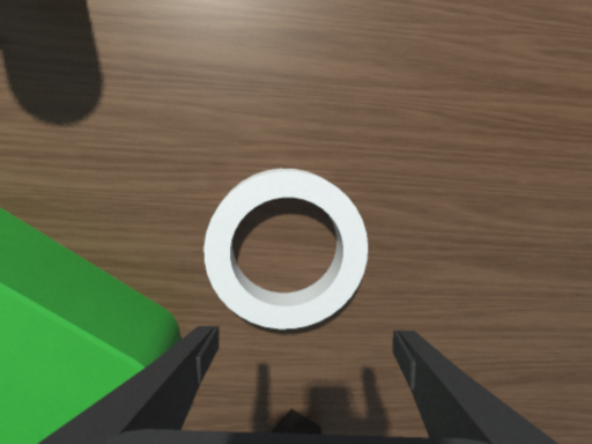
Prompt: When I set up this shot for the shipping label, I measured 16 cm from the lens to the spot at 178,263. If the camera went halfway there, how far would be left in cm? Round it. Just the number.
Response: 8

